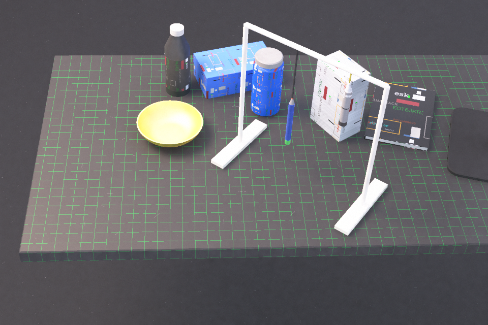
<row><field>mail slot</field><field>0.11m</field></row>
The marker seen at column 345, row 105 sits 1.43m from the camera.
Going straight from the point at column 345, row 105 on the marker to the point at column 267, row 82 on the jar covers 0.29m.
